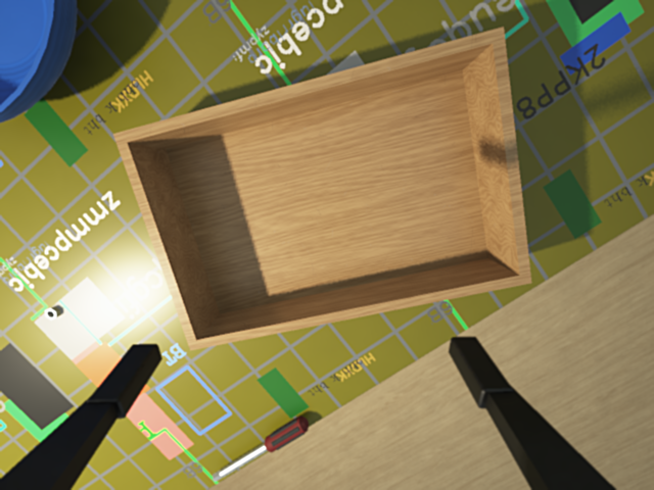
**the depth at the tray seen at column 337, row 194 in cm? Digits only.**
23.7

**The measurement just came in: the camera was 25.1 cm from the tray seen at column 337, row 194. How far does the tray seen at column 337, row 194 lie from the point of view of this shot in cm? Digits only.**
25.1

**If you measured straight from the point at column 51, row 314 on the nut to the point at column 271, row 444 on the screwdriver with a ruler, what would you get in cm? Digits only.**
24.1

